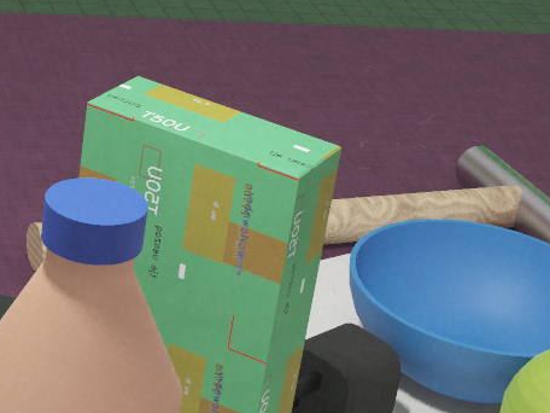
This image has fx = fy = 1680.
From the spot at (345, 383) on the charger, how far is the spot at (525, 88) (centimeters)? About 52.1 cm.
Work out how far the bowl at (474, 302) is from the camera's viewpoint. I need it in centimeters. About 88.4 cm.
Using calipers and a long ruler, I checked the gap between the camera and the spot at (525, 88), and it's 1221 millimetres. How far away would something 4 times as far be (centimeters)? 488.4 cm.
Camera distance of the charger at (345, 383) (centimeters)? About 75 cm.
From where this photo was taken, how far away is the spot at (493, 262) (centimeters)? About 88.7 cm.
